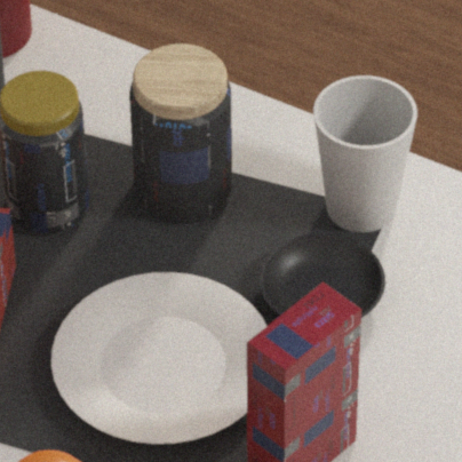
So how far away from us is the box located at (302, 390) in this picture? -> 1.91m
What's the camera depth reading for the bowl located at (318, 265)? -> 2.14m
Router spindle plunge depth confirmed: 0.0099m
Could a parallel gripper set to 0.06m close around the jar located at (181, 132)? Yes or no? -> no
